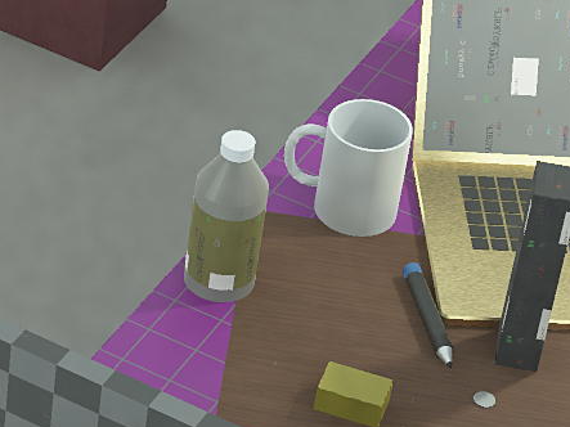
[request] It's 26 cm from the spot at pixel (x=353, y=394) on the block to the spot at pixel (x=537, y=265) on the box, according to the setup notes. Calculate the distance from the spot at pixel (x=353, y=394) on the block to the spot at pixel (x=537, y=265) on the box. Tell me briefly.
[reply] 26 cm
